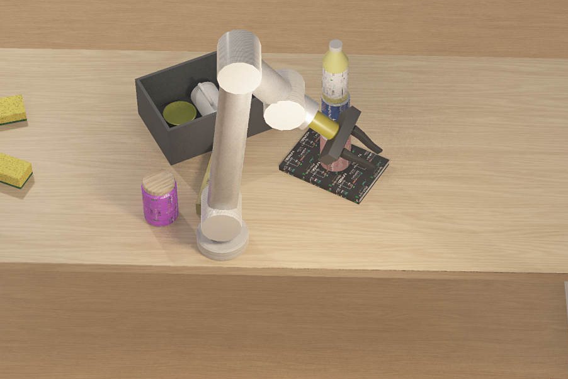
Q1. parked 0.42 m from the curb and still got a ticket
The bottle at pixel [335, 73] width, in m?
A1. 0.06

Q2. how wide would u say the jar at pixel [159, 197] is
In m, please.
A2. 0.08

